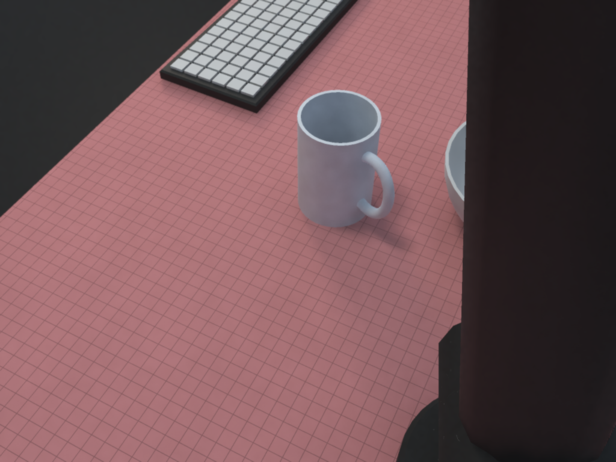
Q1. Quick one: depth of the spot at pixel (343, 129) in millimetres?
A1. 614 mm or so.

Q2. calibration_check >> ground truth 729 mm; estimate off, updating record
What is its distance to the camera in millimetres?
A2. 729 mm.

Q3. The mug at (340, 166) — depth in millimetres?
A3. That's 659 mm.

